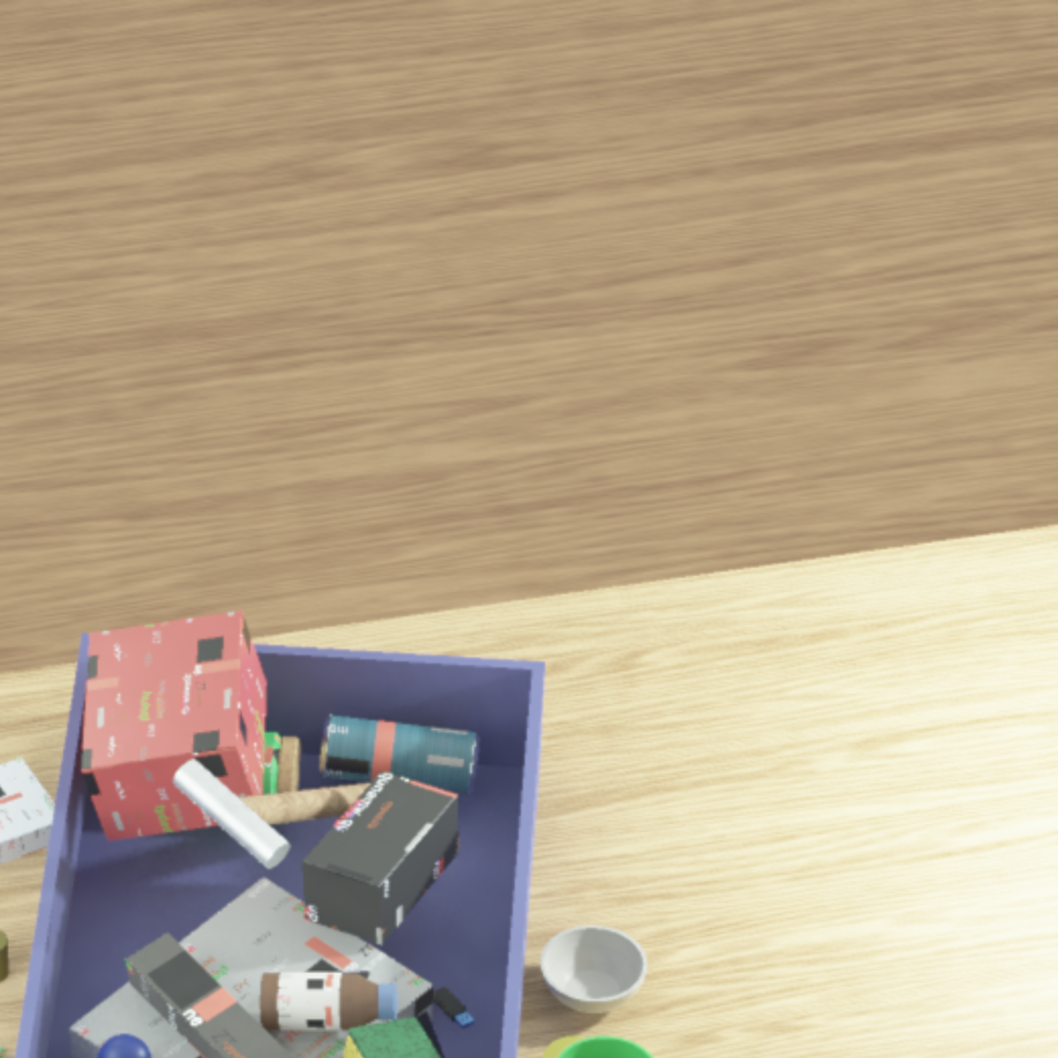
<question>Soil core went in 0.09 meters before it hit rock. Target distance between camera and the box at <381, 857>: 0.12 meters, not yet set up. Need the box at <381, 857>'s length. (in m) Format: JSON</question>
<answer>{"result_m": 0.15}</answer>
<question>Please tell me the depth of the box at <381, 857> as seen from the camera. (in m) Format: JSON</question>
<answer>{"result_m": 5.03}</answer>
